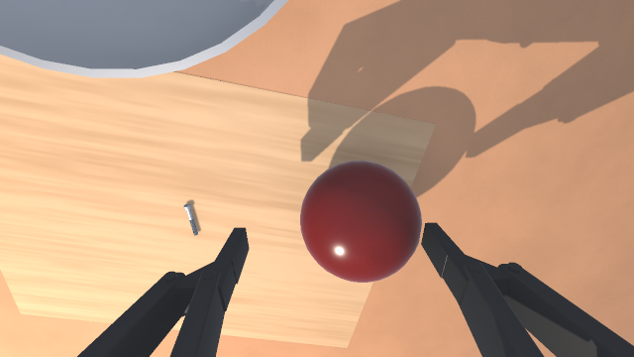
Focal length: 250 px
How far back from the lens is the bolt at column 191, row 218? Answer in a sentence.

I'd say 18 cm.

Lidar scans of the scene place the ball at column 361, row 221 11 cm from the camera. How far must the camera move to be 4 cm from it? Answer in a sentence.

That comes to 7 cm.

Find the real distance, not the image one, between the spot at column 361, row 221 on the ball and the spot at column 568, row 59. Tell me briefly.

15 cm

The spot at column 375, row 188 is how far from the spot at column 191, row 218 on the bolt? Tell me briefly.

13 cm

